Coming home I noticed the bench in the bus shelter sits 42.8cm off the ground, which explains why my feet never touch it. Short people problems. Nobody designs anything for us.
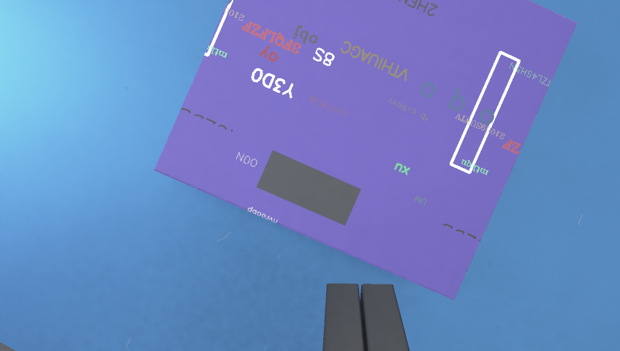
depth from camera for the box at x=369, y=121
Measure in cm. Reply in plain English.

The box at x=369, y=121 is at a depth of 19.6 cm.

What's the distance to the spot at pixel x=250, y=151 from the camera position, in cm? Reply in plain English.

The range from the camera to the spot at pixel x=250, y=151 is 19.4 cm.

